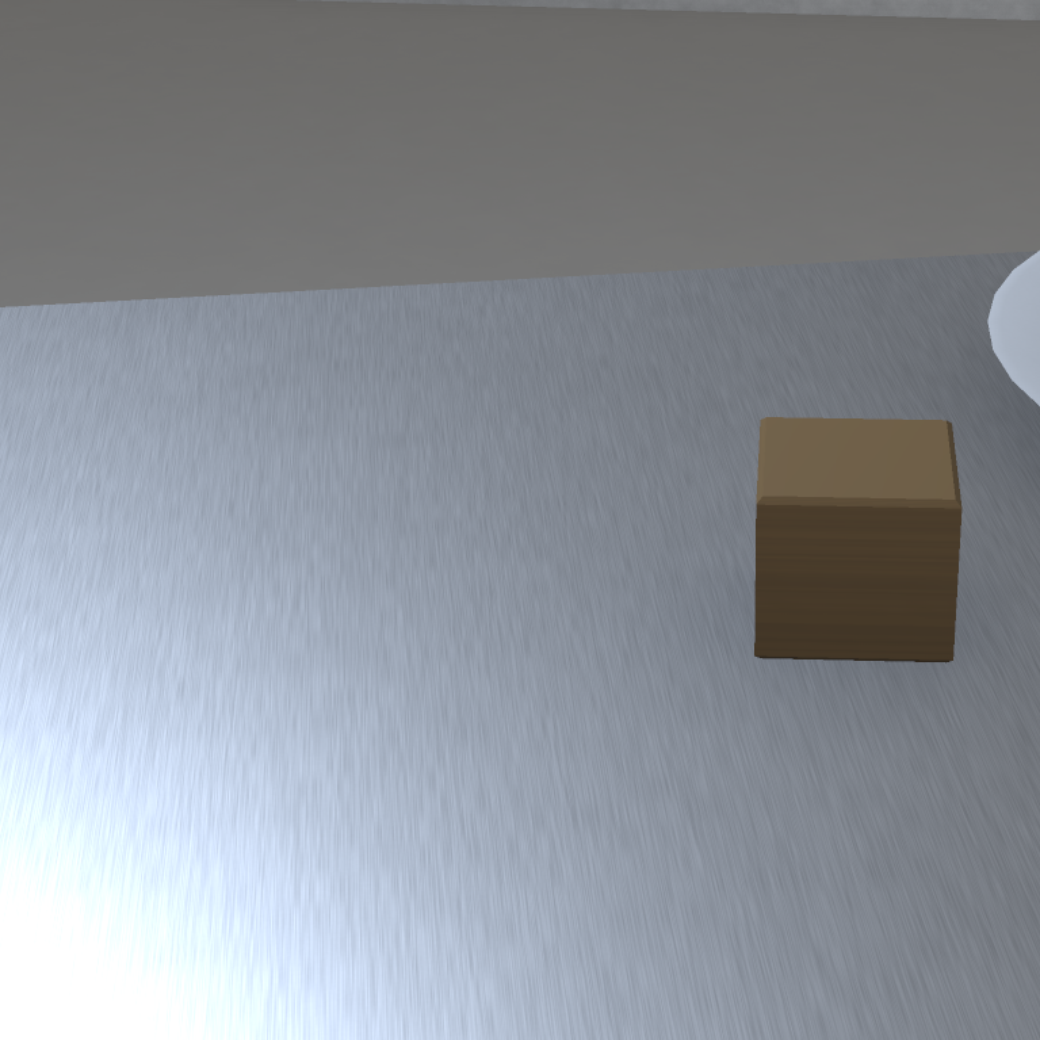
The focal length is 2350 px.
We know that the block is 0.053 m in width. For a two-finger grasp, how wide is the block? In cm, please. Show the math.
Real span = 5.3 cm (your figure)
There's nothing to calculate: the width is 5.3 cm.
